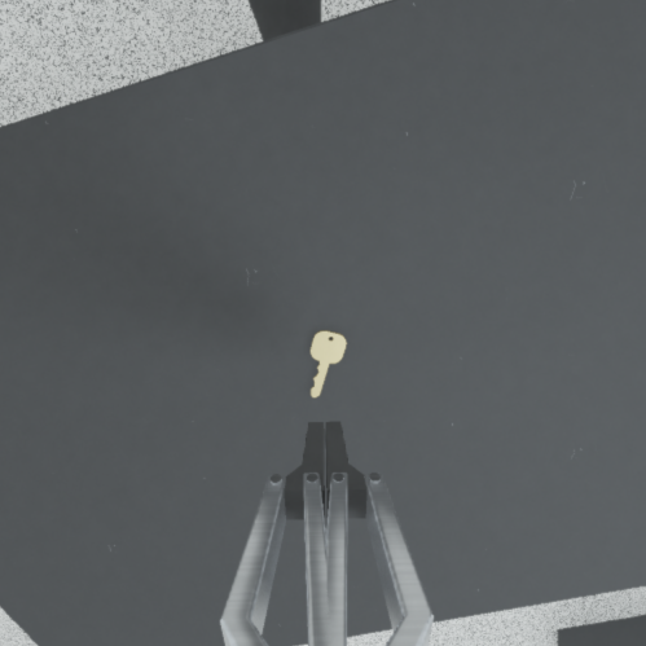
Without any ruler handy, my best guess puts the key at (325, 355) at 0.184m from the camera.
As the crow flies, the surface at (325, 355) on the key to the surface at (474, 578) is 0.301m.
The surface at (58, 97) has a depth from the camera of 0.925m.
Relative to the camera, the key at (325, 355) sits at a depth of 0.247m.
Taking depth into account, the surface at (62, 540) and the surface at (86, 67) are 1.142m apart.
